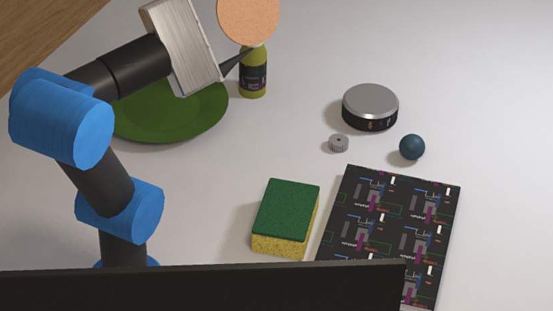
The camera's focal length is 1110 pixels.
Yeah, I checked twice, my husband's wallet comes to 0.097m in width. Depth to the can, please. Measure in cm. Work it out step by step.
True span ~ 8.3 cm
Opposite edges: (342, 105), (397, 110)
Apparent span = sqrt((397 - 342)**2 + (110 - 105)**2) = 55 px
Distance from the camera = focal length * true span / apparent span = 1110 * 8.3 / 55 = 167.5 cm
